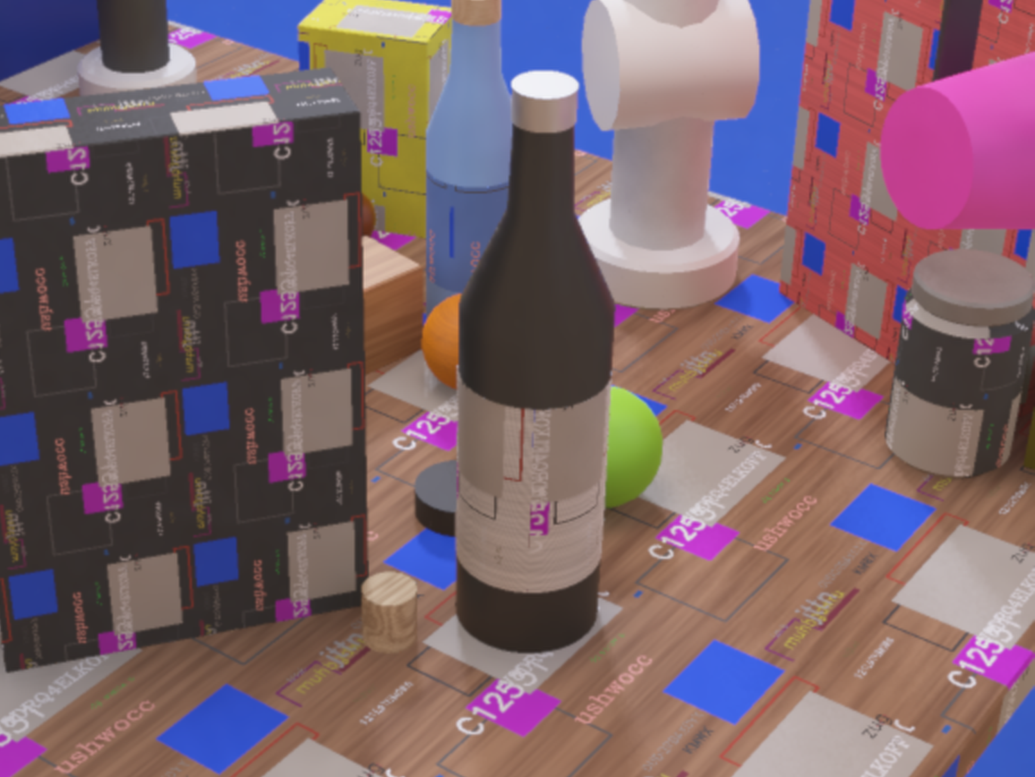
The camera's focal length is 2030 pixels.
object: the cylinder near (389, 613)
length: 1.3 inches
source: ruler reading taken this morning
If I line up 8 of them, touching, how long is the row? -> 10.4 inches.
